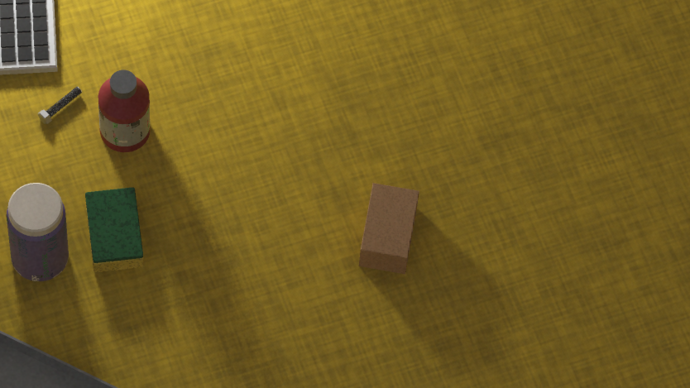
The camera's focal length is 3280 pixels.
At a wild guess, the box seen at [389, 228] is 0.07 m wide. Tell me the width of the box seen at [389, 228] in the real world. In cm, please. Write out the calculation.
Distance from the camera ≈ 363.9 cm
Opposite edges: (365, 224), (412, 232)
Size in the image = √((412 - 365)² + (232 - 224)²) = 48 px
Physical size = distance from the camera × size in the image / focal length = 363.9 × 48 / 3280 = 5.3 cm
